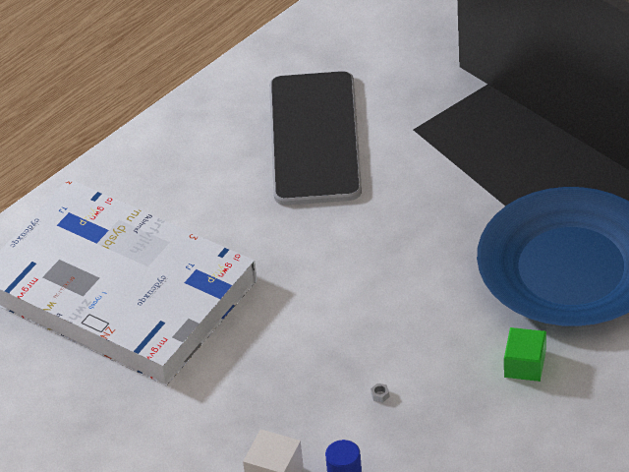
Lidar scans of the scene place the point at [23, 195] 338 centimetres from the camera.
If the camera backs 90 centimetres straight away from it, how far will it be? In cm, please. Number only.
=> 428
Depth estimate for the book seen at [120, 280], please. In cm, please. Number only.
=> 203
